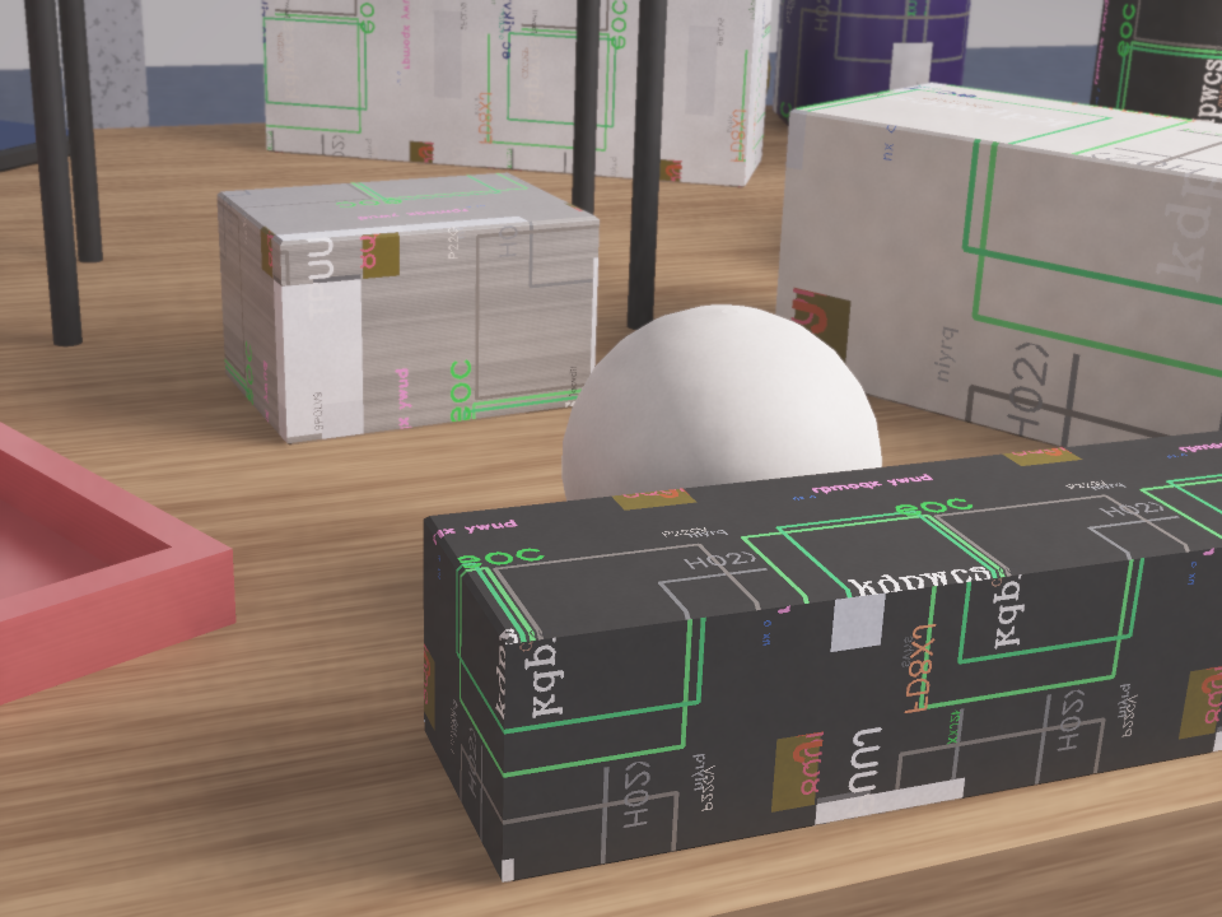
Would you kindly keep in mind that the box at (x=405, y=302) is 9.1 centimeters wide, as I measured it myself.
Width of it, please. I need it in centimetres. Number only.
9.1

